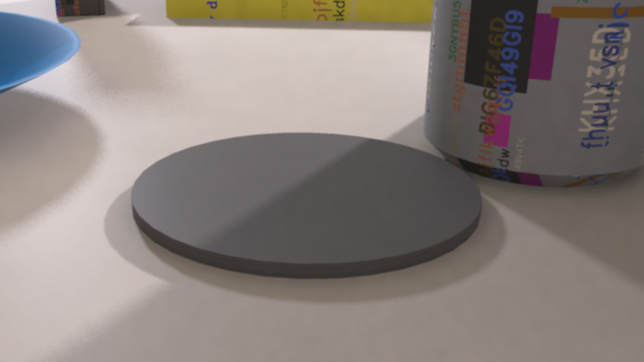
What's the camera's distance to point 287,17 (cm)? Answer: 49.6
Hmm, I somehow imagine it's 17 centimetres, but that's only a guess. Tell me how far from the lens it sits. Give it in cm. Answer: 49.6
